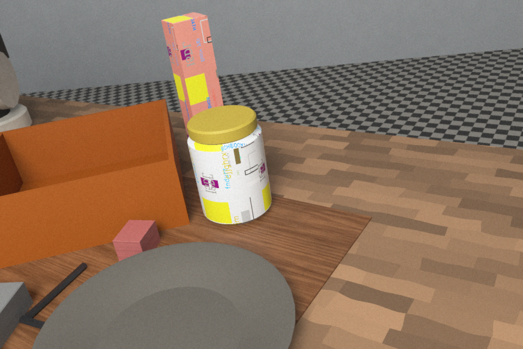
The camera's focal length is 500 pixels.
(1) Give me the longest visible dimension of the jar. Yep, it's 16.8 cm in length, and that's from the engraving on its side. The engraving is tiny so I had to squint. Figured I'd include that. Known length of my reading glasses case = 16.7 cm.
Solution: 16.8 cm
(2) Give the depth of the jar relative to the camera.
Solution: 65.3 cm
